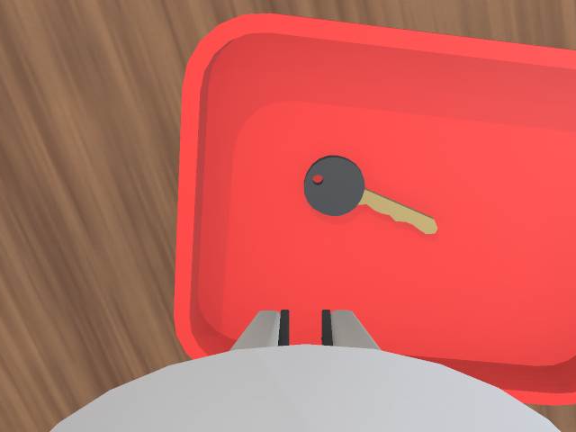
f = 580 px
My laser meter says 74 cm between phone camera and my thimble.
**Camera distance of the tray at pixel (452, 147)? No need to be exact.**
Roughly 22 cm from the viewpoint.

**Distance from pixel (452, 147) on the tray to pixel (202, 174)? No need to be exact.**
They're about 9 cm apart.

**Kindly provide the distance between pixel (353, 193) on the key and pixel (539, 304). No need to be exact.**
I get 10 cm.

